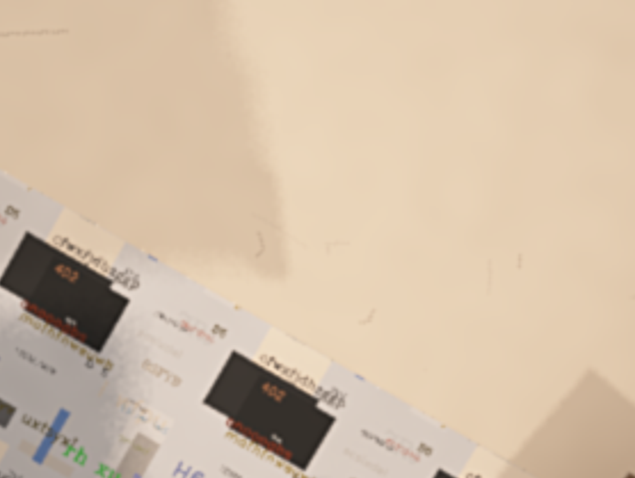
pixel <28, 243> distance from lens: 21.4 cm.
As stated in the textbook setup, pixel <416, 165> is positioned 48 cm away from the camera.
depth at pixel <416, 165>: 48 cm.
